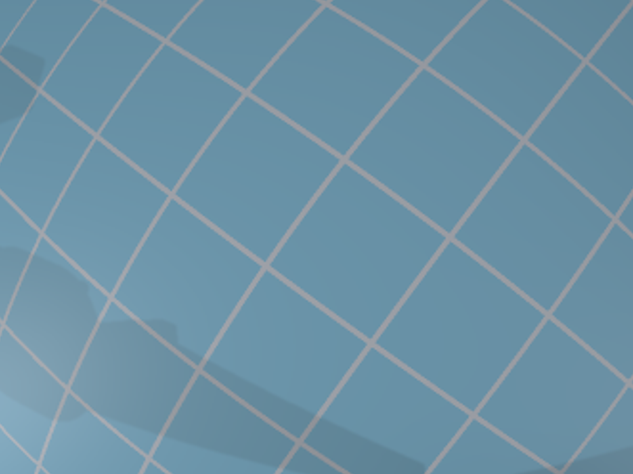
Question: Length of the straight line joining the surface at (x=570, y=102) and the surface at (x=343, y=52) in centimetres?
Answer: 8.9 cm

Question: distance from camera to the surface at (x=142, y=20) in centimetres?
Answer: 18.3 cm

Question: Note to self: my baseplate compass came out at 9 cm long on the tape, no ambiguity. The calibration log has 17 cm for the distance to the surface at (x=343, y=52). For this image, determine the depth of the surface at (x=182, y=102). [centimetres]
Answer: 17.7 cm

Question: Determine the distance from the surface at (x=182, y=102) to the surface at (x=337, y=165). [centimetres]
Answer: 6.8 cm

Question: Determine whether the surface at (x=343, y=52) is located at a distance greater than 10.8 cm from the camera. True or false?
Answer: True

